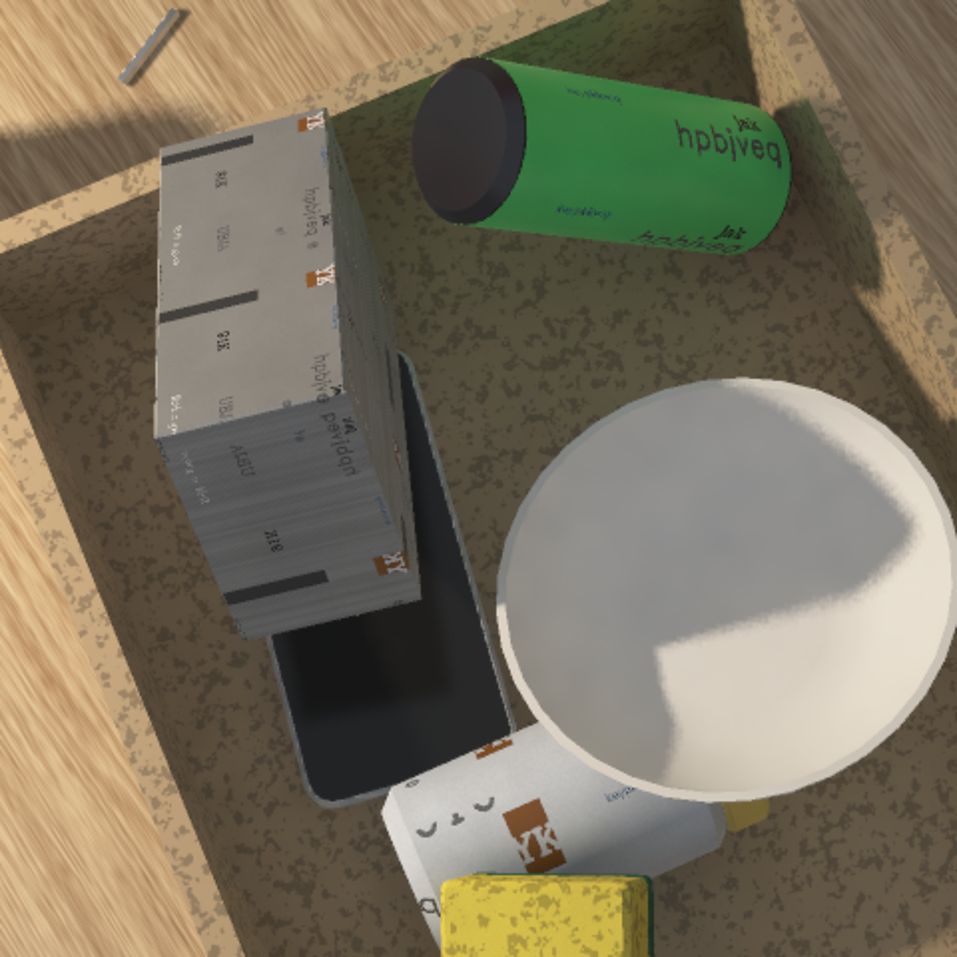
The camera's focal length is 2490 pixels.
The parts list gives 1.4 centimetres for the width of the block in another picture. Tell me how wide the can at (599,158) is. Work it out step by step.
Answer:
Distance ≈ 81.0 cm
Endpoints: (593, 237), (610, 81)
Apparent size = √((610 − 593)² + (237 − 81)²) = 157 px
Actual size = distance × apparent size ÷ focal length = 81.0 × 157 ÷ 2490 = 5.1 cm
